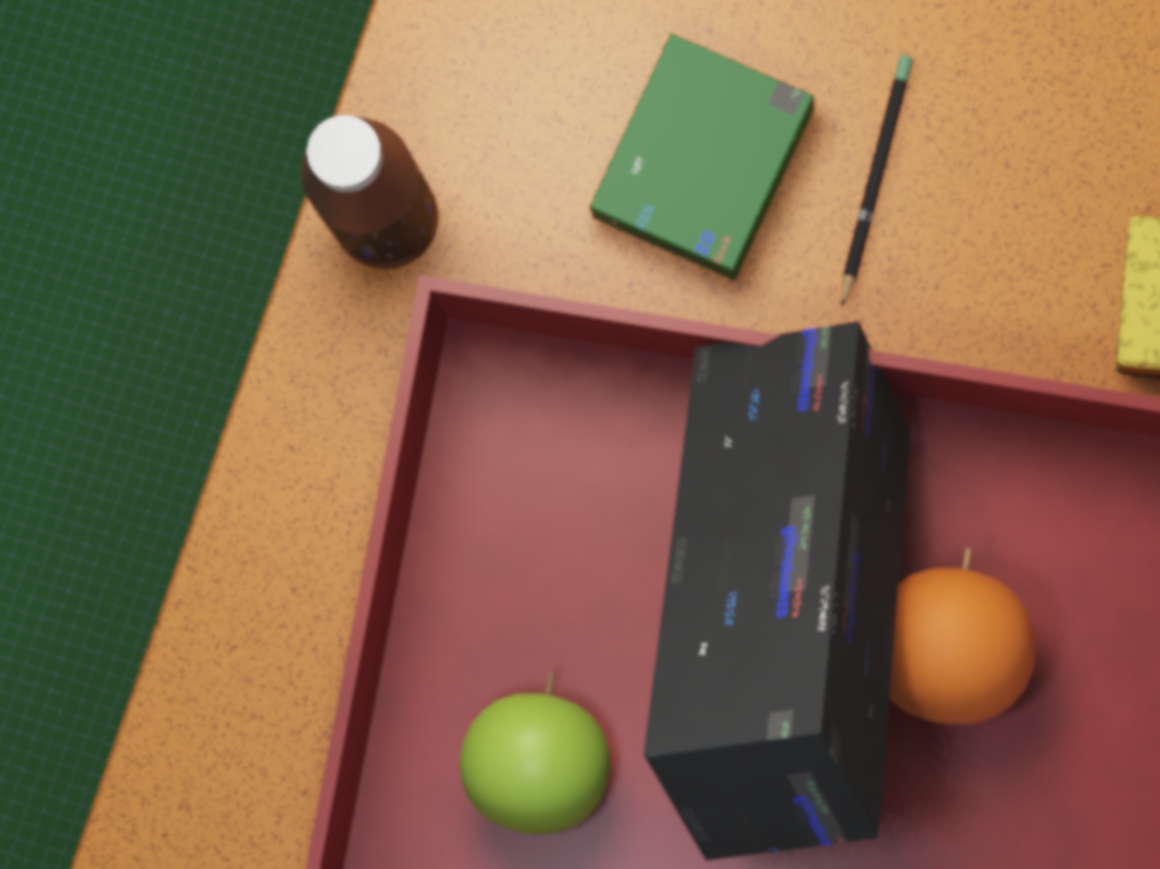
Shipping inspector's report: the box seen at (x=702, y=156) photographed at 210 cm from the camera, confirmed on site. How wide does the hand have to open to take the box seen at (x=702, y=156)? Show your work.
Depth ≈ 210.0 cm, as given
Endpoints: (627, 122), (775, 190)
Apparent span = √((775 − 627)² + (190 − 122)²) = 163 px
Focal length ≈ 4050 px
Real span = depth × apparent span ÷ focal length = 210.0 × 163 ÷ 4050 = 8.5 cm
